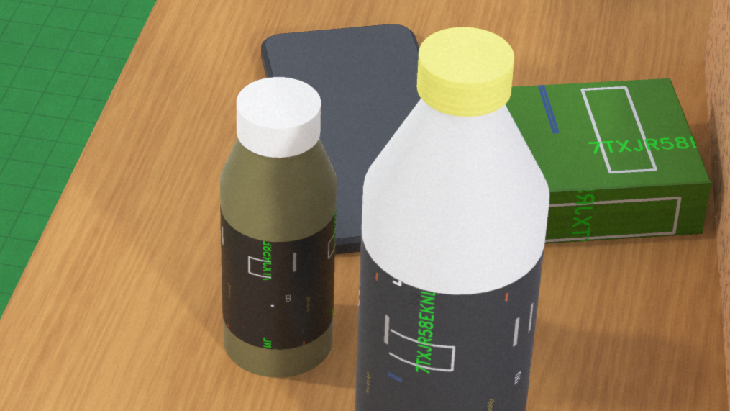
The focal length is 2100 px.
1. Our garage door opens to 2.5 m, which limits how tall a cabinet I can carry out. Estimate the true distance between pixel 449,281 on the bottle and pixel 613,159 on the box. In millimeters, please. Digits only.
206
